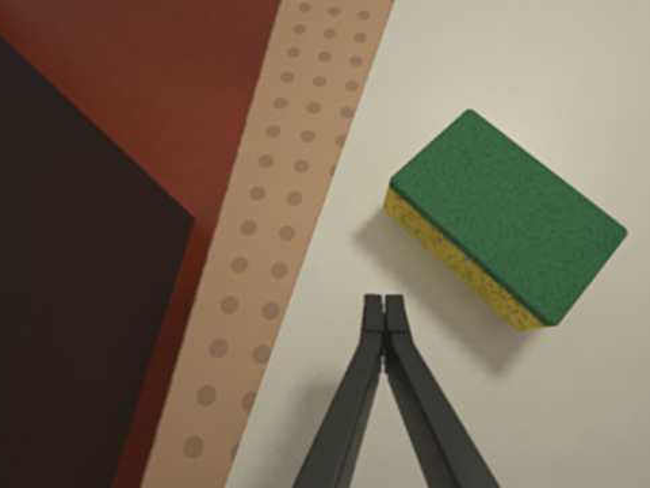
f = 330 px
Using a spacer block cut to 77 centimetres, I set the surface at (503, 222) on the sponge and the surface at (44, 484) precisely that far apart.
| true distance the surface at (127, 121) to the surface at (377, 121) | 104.4 centimetres |
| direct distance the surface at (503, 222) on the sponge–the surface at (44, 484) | 77 centimetres |
